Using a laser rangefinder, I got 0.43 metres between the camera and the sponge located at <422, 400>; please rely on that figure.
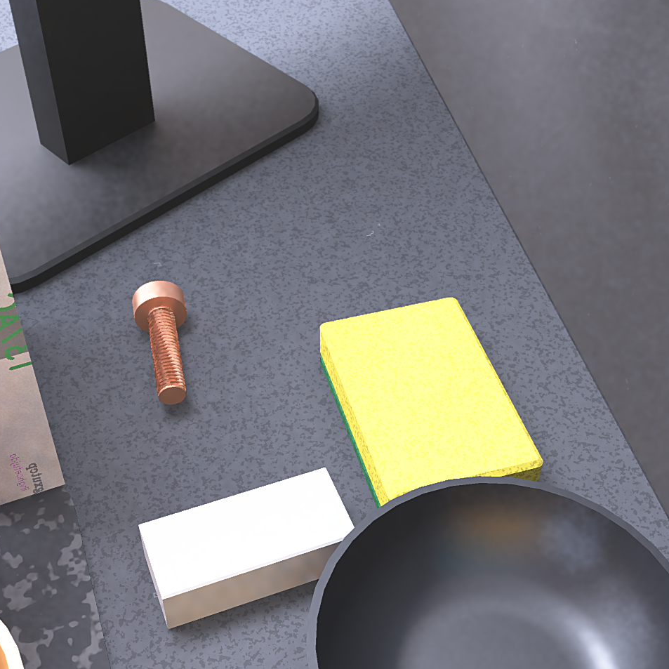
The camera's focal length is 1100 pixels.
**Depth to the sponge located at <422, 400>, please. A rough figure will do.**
0.43 metres

